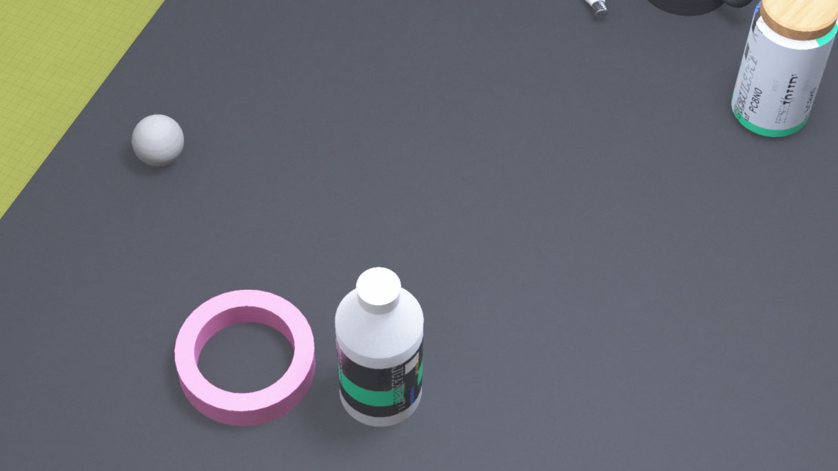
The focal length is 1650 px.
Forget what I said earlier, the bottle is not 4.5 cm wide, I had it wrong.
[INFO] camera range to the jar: 128.2 cm
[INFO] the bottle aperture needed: 6.1 cm
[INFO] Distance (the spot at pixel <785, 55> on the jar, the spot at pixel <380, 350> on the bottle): 41.1 cm
